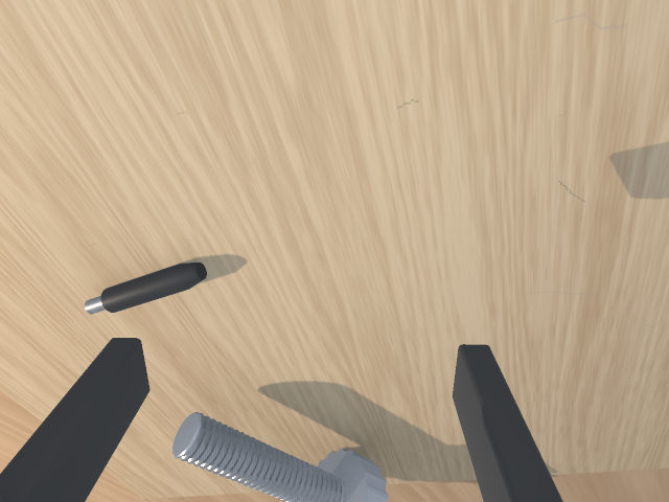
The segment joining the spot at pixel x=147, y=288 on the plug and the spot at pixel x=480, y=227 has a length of 113 mm.
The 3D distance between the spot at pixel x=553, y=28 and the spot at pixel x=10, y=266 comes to 187 mm.
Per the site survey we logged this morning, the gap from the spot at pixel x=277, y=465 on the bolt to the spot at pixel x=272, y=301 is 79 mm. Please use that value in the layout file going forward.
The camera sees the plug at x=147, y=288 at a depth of 149 mm.
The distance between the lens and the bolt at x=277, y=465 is 196 mm.
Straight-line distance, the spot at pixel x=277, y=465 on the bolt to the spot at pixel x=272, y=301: 79 mm.
